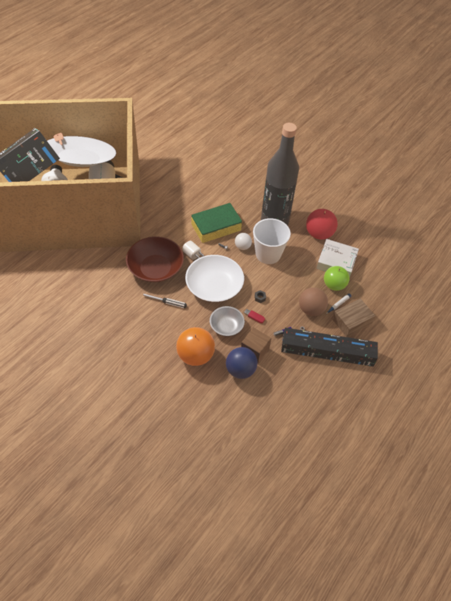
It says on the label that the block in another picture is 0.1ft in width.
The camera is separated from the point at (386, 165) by 5.5ft.
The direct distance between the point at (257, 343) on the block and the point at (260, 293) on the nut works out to 0.6ft.
